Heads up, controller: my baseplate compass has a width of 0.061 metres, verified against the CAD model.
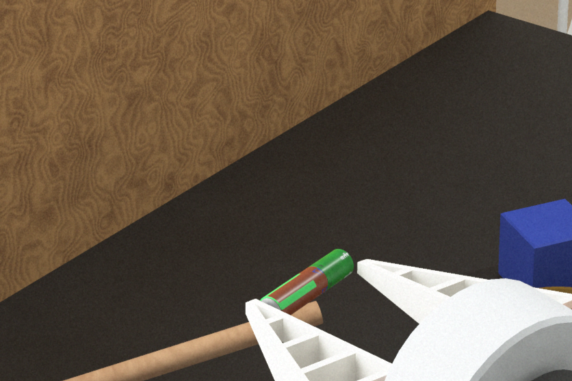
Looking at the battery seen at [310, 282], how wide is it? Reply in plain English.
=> I'd put it at 0.01 metres.
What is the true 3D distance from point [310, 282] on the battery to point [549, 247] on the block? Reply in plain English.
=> Just about 0.607 metres.
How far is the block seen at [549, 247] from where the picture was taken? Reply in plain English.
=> The camera is 1.298 metres from the block seen at [549, 247].
